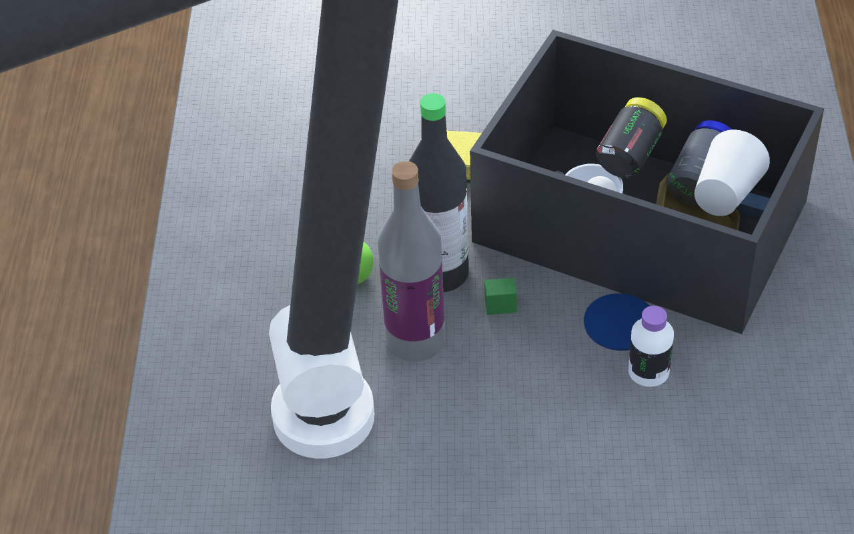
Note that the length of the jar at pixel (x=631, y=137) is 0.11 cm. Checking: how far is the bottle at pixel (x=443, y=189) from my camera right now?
Around 2.04 m
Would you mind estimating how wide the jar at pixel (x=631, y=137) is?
Around 0.06 m
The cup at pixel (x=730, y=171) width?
Around 0.07 m
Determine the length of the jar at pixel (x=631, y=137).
0.11 cm can't be right. It looks like about 0.11 m.
